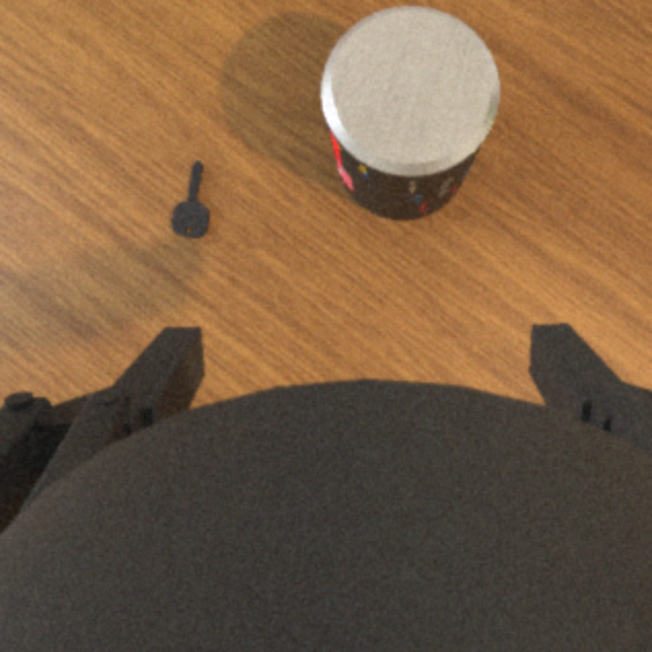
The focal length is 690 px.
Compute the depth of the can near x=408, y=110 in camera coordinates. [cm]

That's 26.9 centimetres.

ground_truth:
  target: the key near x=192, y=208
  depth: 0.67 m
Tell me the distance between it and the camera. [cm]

The depth is 67 centimetres.

